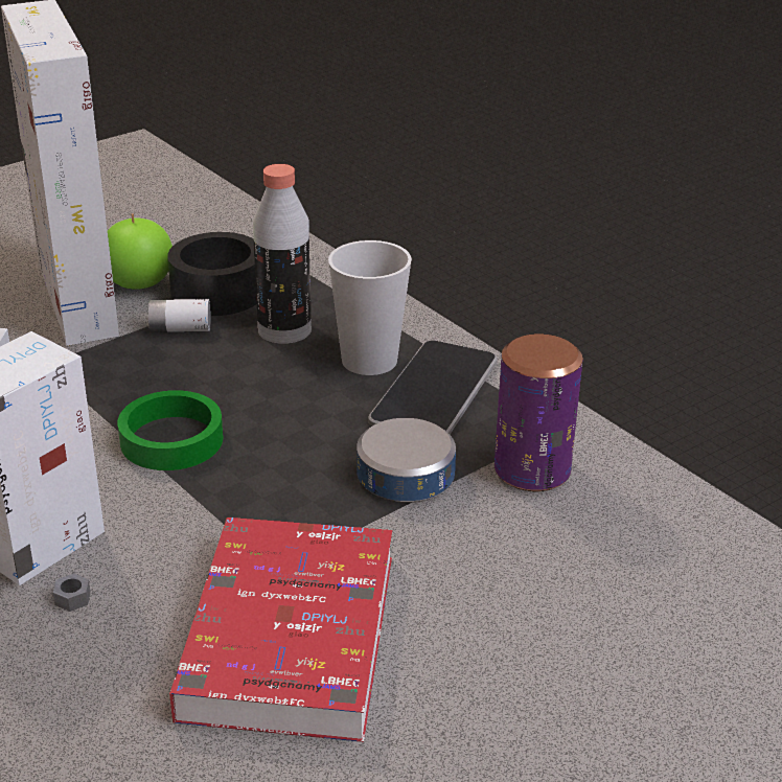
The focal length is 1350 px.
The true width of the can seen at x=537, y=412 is 65 mm.
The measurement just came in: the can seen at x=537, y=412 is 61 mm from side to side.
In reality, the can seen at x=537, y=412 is 61 mm wide.
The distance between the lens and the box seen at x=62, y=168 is 1198 mm.
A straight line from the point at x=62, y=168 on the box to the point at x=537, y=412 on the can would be 478 mm long.
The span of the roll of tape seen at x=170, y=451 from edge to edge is 87 mm.
